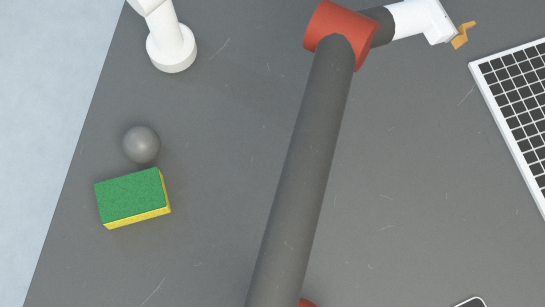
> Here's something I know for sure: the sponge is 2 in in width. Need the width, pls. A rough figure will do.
2 in
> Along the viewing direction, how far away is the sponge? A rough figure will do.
28 in
